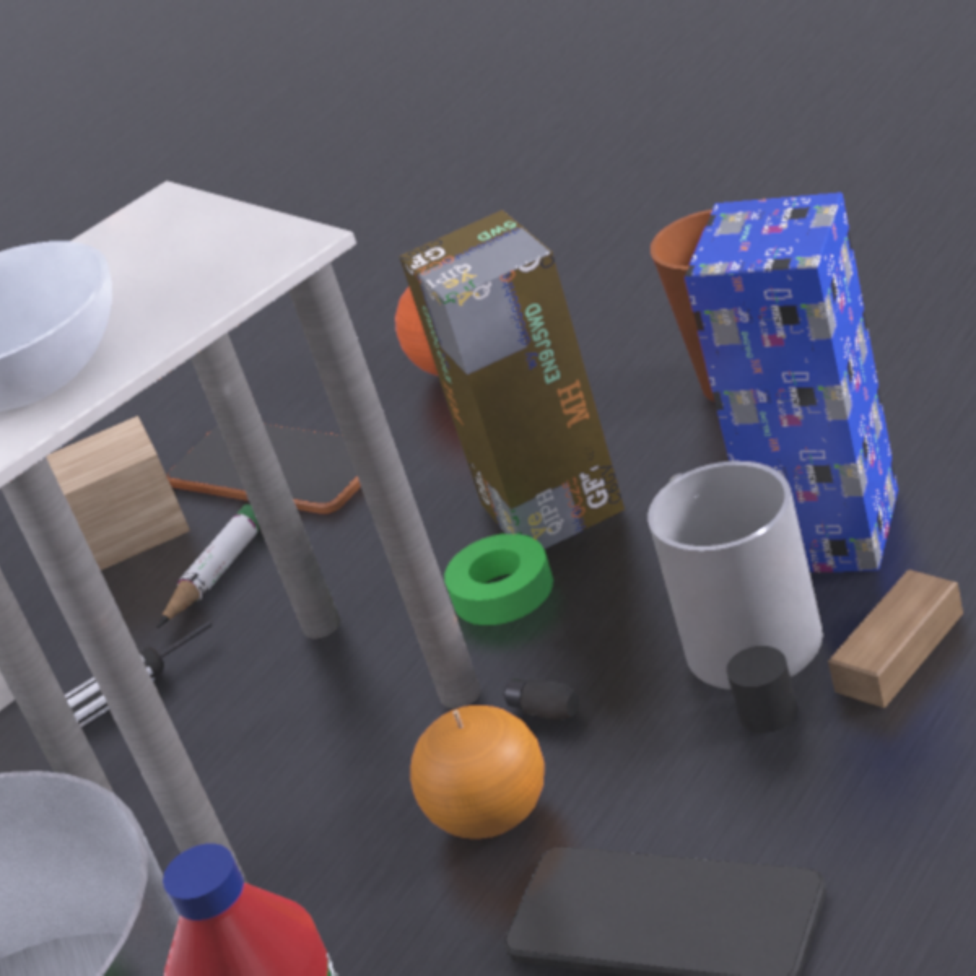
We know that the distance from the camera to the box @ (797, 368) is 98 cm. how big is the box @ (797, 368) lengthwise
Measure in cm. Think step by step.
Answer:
Depth = 98.0 cm (from the question)
Edges: (757, 201), (827, 572)
Apparent size = sqrt((827 - 757)^2 + (572 - 201)^2) = 378 px
Focal length ≈ 2040 px
Physical size = depth * apparent size / focal length = 98.0 * 378 / 2040 = 18.2 cm
